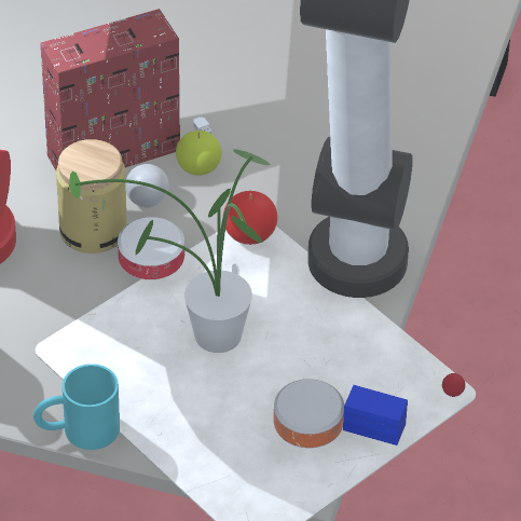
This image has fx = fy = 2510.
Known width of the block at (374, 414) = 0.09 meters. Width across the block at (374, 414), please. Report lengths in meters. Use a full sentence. The span of the block at (374, 414) from edge to edge is 0.09 meters.
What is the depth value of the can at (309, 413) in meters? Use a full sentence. The range from the camera to the can at (309, 413) is 3.55 meters.
